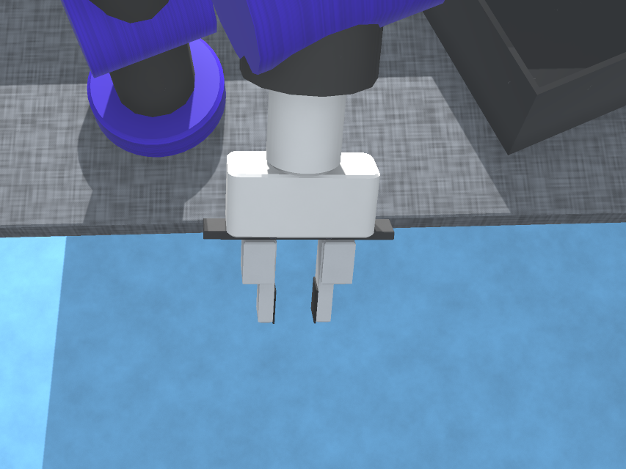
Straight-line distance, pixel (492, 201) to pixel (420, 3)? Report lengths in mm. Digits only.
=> 441
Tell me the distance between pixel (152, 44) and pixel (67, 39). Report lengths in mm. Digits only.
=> 242
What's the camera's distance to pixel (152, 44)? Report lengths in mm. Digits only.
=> 770
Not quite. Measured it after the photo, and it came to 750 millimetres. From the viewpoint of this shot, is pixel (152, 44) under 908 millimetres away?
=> yep
